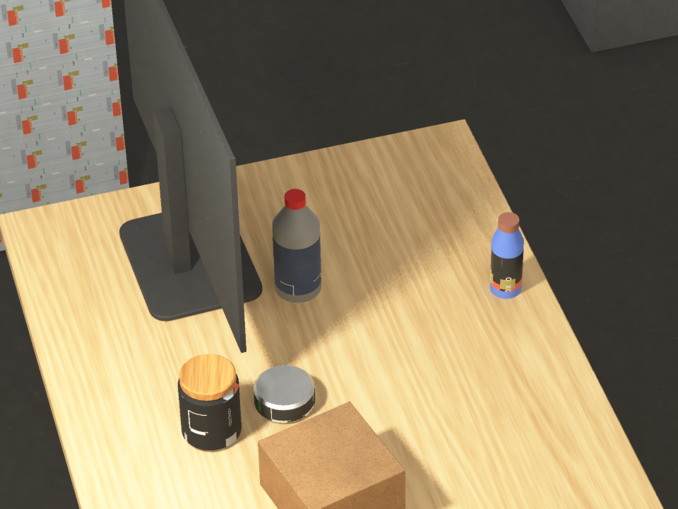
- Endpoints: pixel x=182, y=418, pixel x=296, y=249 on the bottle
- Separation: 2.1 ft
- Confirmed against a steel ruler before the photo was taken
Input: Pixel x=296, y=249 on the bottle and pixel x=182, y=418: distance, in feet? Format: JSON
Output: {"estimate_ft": 2.1}
